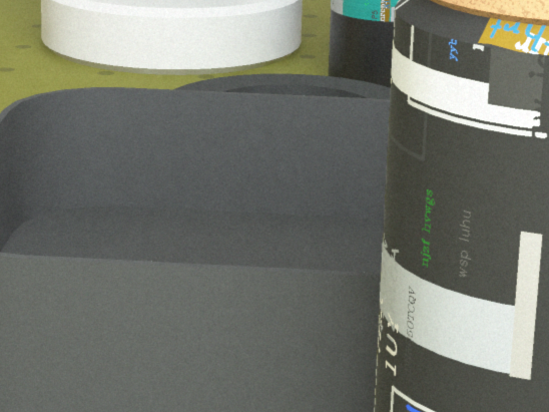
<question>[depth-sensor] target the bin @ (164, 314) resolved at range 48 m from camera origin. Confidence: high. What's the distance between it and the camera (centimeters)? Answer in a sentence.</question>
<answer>Roughly 48.3 centimetres. The 48 m figure must have the wrong number or unit.</answer>
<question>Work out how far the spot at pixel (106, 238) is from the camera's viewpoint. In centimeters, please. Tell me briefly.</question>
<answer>Roughly 63.9 centimetres from the viewpoint.</answer>
